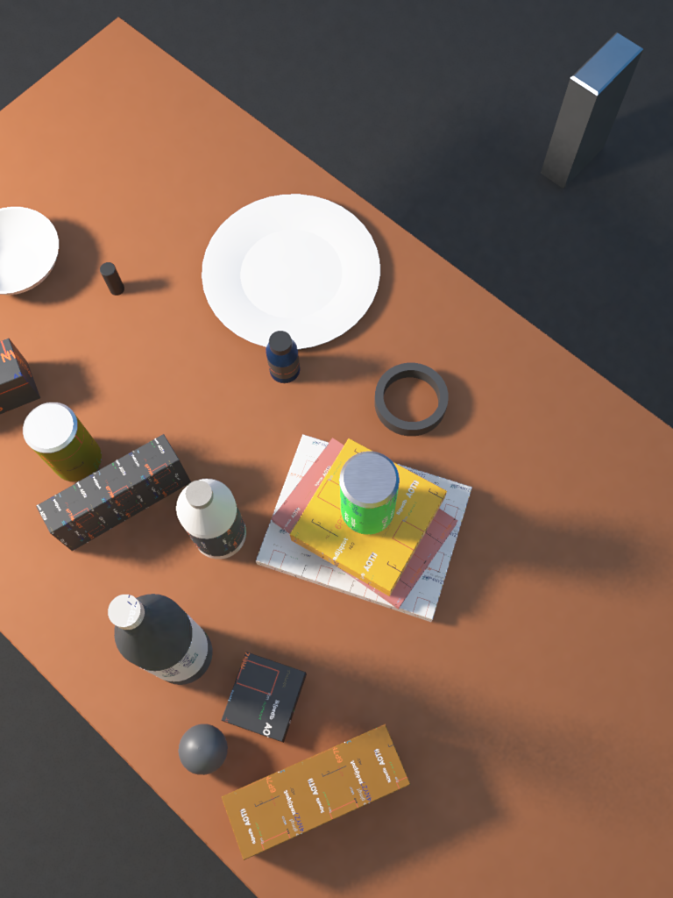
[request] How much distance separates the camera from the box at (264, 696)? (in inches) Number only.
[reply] 41.8
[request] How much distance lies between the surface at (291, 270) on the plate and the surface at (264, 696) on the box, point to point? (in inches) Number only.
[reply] 23.5
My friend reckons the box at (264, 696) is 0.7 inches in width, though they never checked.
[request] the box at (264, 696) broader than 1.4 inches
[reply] Yes.
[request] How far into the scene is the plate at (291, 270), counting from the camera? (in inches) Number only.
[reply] 50.8
